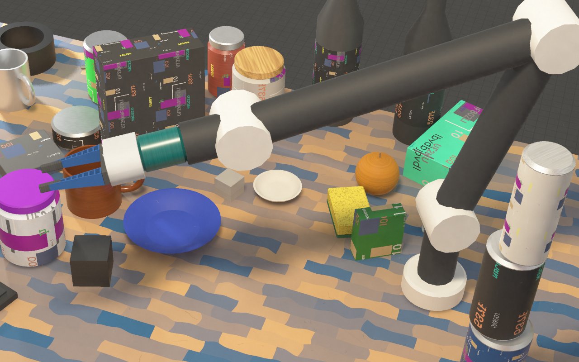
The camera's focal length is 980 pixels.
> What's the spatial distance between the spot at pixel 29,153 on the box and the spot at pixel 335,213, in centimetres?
It's about 49 centimeters.
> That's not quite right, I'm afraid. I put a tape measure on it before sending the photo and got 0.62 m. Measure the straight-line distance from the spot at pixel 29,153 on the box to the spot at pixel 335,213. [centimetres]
62 centimeters, going by the figure you gave.
